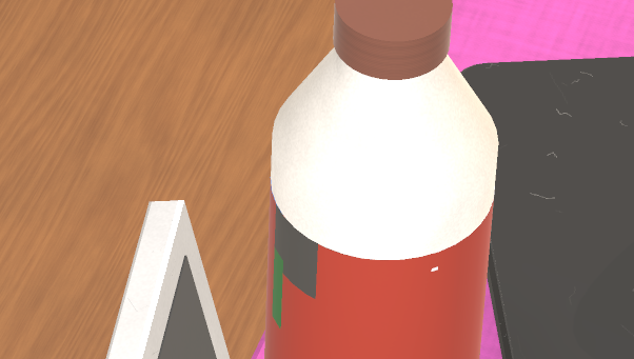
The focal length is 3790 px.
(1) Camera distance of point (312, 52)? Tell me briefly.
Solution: Along the camera's viewing axis, point (312, 52) is 225.7 cm out.
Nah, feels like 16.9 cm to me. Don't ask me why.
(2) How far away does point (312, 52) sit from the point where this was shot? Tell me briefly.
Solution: Along the camera's viewing axis, point (312, 52) is 225.7 cm out.
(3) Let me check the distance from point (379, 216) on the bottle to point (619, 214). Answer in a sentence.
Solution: Going straight from point (379, 216) on the bottle to point (619, 214) covers 16.5 cm.
